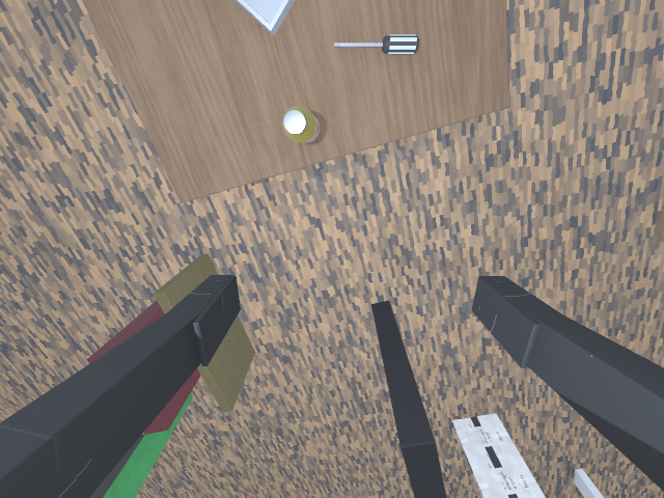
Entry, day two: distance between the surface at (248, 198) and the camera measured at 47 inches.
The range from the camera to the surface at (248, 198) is 47 inches.
